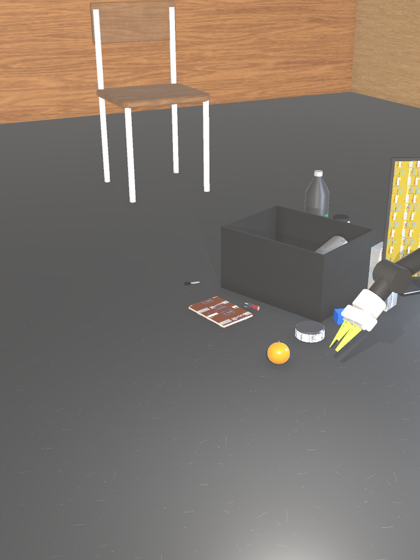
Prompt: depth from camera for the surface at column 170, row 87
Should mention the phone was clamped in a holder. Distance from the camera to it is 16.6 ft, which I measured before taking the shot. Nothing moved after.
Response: 16.6 ft

